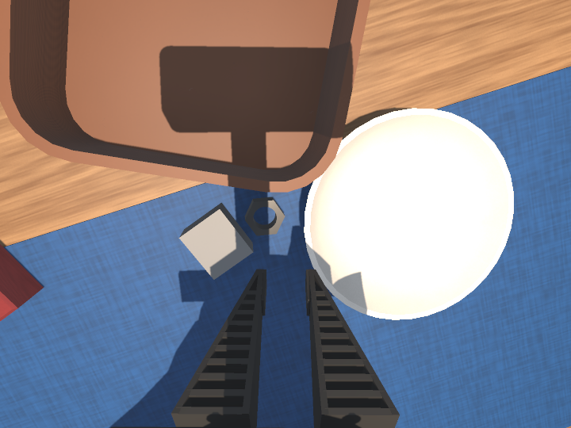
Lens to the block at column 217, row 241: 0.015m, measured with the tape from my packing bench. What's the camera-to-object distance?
That 0.015m doesn't fit this picture. I'd estimate 0.197m.
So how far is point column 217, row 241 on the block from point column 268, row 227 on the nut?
Approximately 0.03m.
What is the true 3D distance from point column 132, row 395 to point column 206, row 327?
roughly 0.064m
